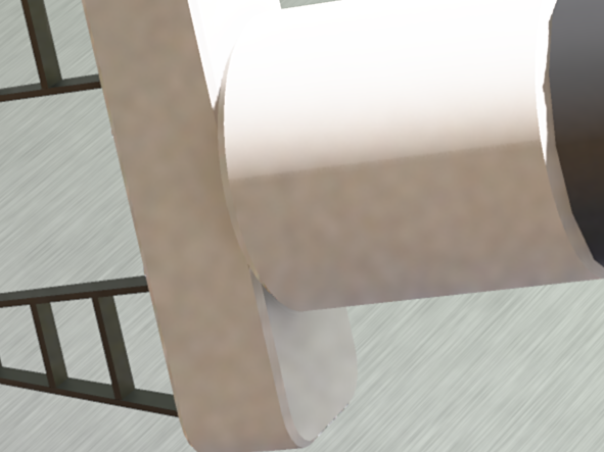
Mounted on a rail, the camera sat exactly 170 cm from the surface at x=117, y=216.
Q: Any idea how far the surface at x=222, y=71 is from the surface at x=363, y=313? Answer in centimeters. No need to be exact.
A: 111 cm
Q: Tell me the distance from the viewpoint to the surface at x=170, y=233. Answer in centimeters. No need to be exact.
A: 54 cm
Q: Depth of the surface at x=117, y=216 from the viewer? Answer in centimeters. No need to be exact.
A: 170 cm
